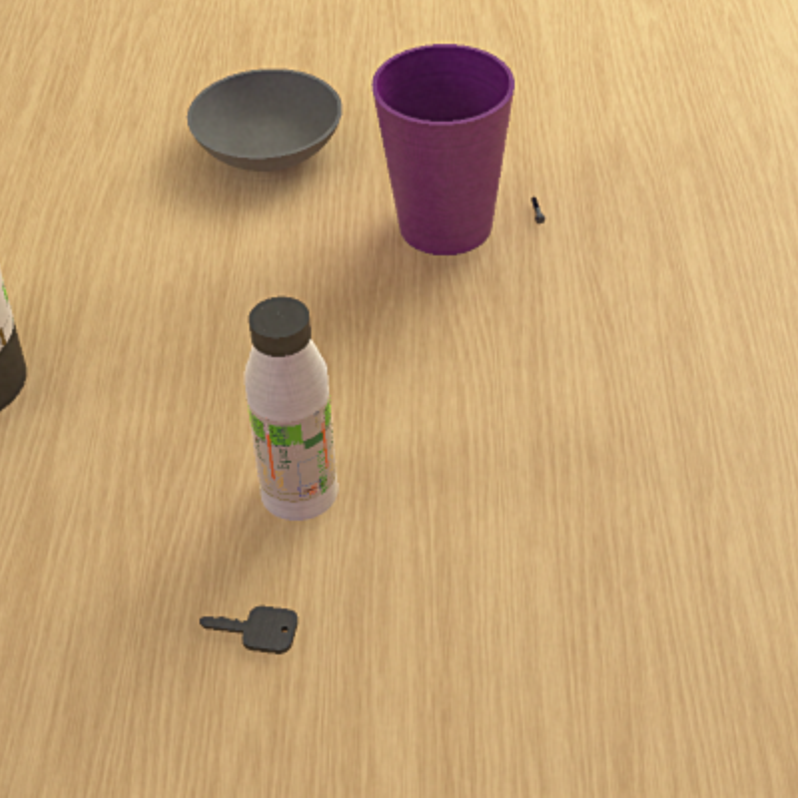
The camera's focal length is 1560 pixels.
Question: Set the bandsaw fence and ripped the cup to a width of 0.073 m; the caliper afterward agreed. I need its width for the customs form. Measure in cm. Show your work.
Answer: Physical span ≈ 7.3 cm (your figure)
No estimate is needed, so the answer is 7.3 cm.
